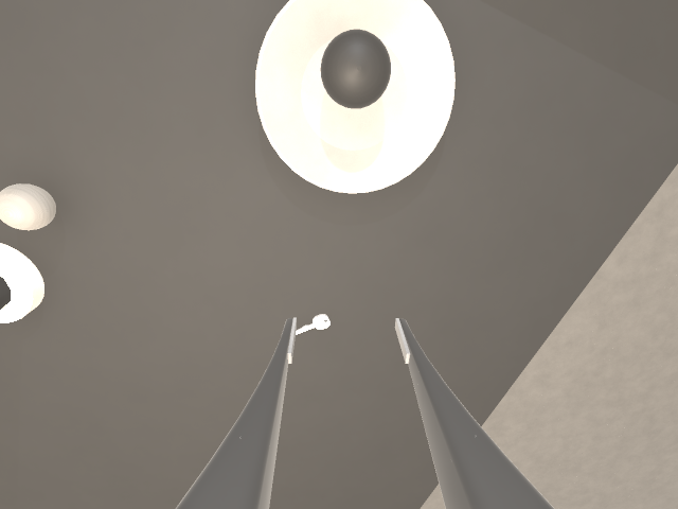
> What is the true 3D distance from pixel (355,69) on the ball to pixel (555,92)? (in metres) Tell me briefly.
About 0.204 meters apart.
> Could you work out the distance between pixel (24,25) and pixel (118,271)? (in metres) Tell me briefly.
Just about 0.226 meters.
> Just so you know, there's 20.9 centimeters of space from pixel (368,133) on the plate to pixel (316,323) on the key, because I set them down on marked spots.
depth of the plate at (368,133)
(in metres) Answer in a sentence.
It's 0.314 meters away.
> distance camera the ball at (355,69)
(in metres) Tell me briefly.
0.245 meters.
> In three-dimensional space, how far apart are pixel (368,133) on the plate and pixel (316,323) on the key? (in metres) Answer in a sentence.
I get 0.209 meters.
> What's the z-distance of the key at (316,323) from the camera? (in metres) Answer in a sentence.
That's 0.394 meters.
